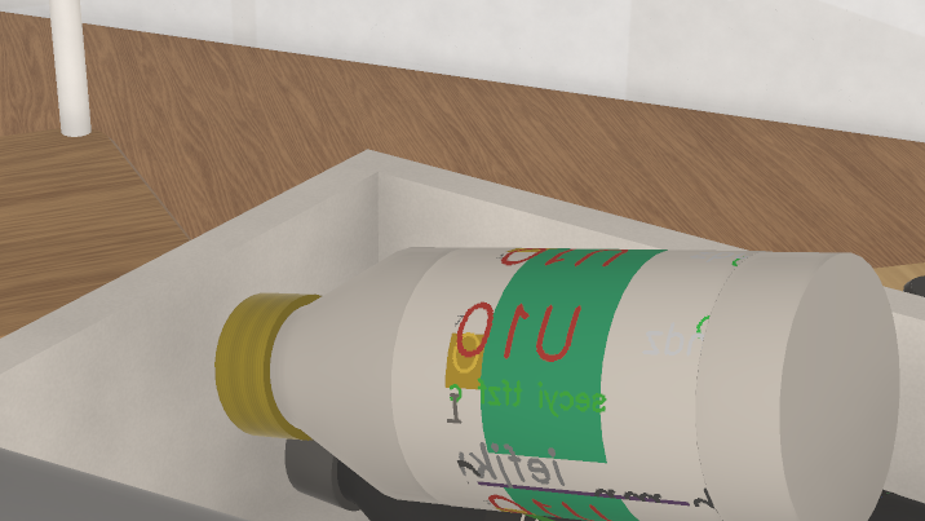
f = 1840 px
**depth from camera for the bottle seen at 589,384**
The bottle seen at 589,384 sits about 31.2 centimeters away.

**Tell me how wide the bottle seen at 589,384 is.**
Close to 4.8 centimeters.

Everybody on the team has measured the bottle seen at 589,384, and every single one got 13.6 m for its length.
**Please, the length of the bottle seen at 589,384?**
I think there's been a mix-up: it looks like 13.6 centimeters, not 13.6 m.

